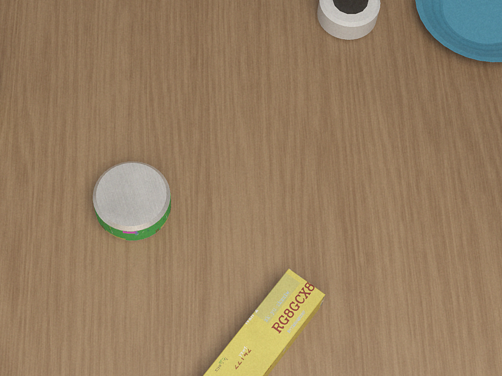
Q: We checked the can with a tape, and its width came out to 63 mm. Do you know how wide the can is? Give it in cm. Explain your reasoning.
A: Physical size = 6.3 cm (from the question)
Answer: 6.3 cm
